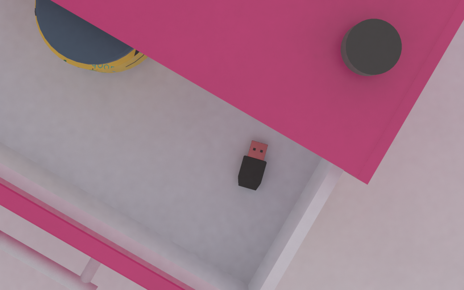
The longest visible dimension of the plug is 3.4 centimetres.
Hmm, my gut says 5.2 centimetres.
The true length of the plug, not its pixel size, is 3.4 centimetres.
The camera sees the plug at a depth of 96.1 centimetres.
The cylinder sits 79.1 centimetres from the camera.
